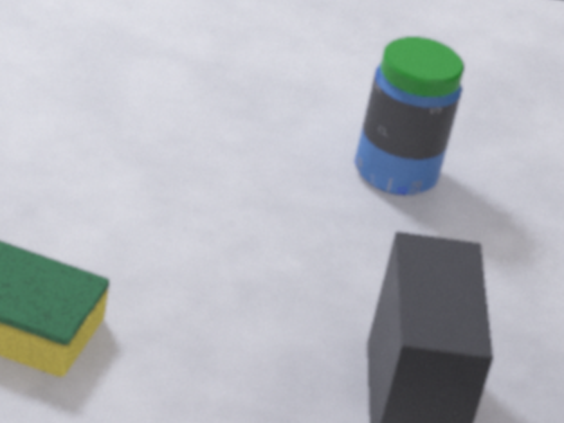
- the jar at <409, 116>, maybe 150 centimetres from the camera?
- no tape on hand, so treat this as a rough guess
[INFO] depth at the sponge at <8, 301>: 119.8 centimetres.
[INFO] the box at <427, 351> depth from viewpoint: 113.3 centimetres.
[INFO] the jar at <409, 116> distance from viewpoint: 136.3 centimetres.
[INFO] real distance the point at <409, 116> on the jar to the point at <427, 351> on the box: 27.2 centimetres.
